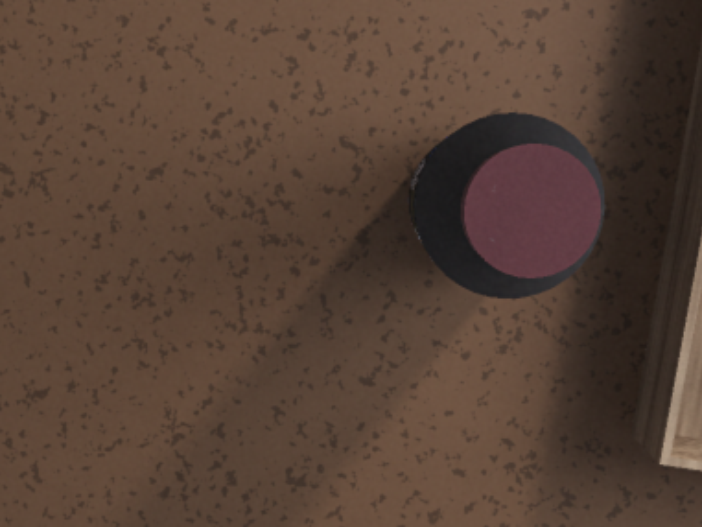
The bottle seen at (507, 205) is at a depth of 25.3 centimetres.
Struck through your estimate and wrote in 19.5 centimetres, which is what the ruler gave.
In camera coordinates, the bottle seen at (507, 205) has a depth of 19.5 centimetres.
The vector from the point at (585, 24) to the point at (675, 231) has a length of 6.1 centimetres.
